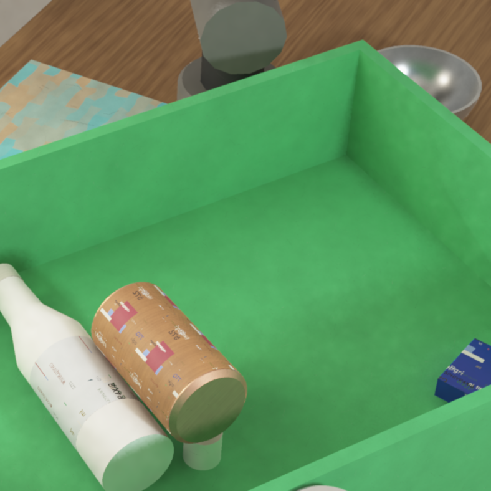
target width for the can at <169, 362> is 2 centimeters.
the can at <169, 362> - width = 6.4 centimeters.
